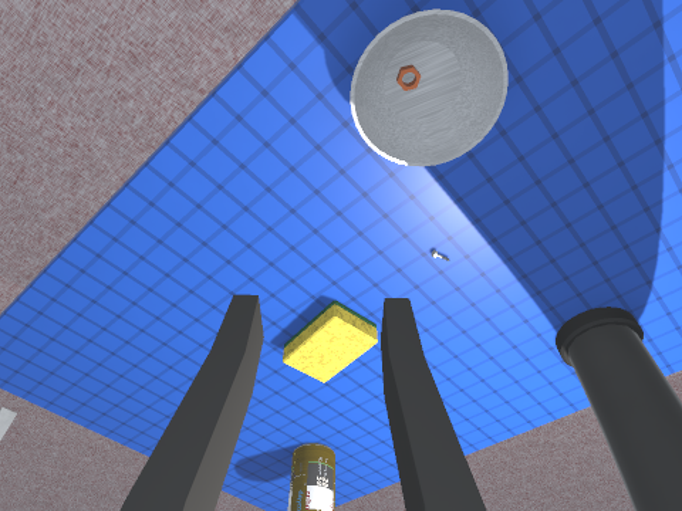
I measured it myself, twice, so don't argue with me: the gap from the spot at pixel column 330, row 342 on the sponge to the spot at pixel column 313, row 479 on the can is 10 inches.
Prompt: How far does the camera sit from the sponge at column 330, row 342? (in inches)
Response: About 20.2 inches.

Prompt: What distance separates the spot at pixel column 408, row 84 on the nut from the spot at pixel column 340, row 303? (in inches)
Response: About 9.7 inches.

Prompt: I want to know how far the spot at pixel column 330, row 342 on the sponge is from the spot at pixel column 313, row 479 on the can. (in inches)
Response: 10 inches.

